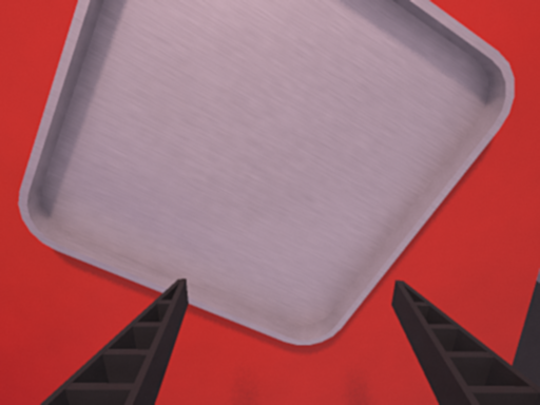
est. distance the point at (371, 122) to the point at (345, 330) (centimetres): 21.7
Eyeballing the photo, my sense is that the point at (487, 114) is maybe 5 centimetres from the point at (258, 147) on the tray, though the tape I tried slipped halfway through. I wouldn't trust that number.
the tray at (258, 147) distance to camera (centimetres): 28
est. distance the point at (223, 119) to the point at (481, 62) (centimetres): 20
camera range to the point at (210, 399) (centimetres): 39.4
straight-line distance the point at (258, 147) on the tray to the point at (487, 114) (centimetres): 18.2
